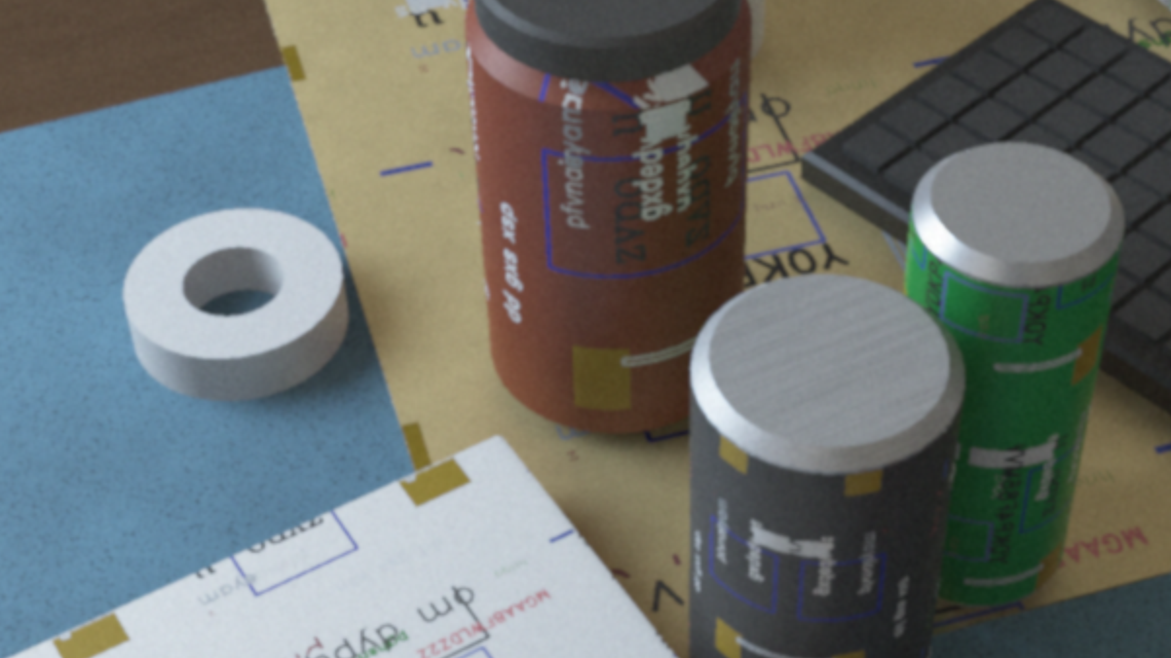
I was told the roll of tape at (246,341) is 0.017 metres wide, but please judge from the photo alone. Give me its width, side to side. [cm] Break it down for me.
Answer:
Depth: about 71.2 cm
Edges: (131, 326), (341, 284)
Size in pixels = sqrt((341 - 131)^2 + (326 - 284)^2) = 214 px
Focal length: about 2290 px
True size = depth * size in pixels / focal length = 71.2 * 214 / 2290 = 6.7 cm
